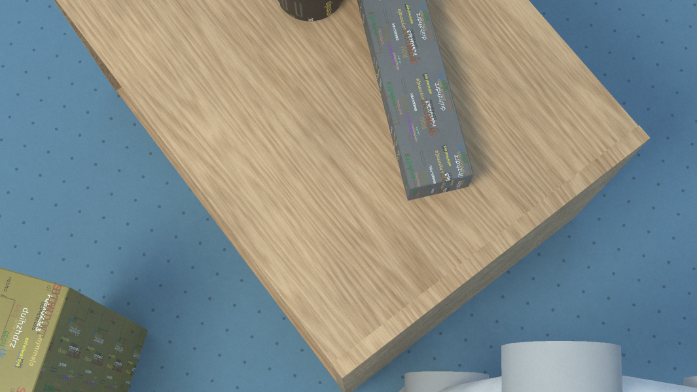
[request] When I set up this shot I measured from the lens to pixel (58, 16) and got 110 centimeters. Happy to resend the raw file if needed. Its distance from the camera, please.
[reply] 110 centimeters
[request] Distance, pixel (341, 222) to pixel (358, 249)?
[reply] around 2.3 centimeters
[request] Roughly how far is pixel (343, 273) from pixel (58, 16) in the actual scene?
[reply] around 52.3 centimeters
